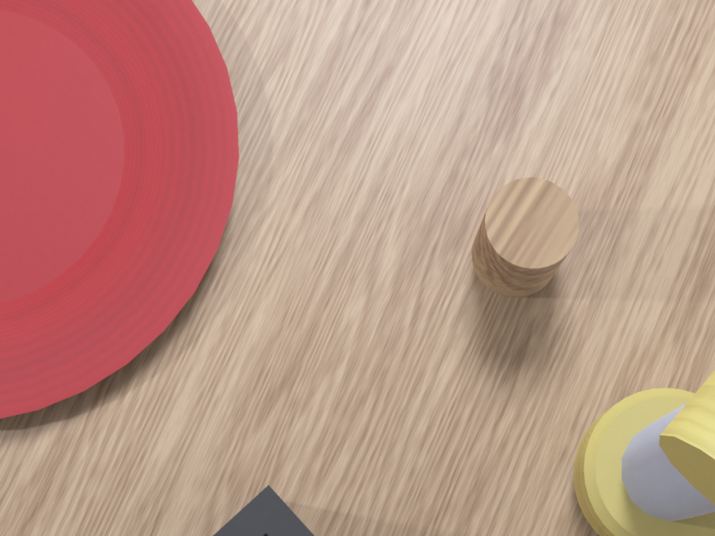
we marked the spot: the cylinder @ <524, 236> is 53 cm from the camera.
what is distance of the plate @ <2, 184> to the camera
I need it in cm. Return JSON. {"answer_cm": 57.7}
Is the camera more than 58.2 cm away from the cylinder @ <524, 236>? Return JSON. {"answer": false}
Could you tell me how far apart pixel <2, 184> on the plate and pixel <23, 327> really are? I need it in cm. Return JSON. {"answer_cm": 5.4}
